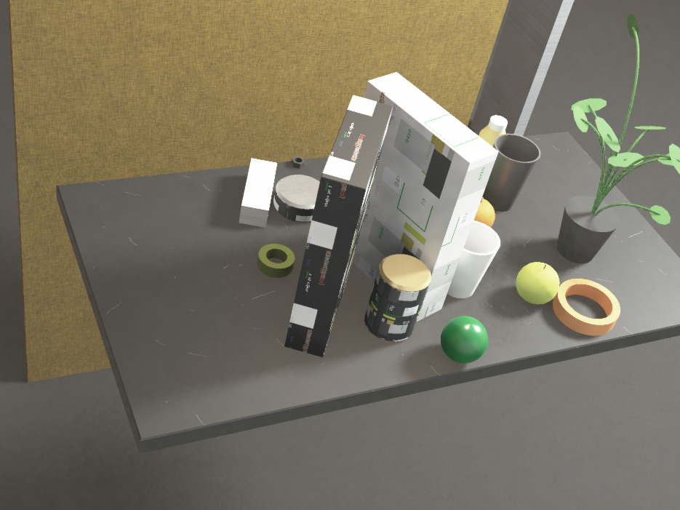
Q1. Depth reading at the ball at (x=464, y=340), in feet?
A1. About 4.5 ft.

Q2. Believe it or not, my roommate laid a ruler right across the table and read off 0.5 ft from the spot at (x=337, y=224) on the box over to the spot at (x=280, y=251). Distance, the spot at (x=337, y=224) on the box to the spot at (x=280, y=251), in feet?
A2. According to the information above, 0.5 ft.

